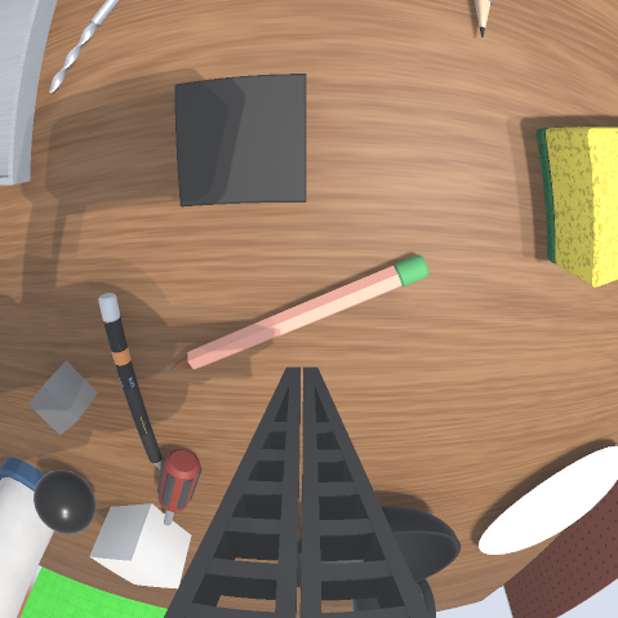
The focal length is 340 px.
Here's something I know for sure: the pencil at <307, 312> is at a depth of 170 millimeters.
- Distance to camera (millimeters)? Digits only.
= 170
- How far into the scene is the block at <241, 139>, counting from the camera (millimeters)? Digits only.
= 118
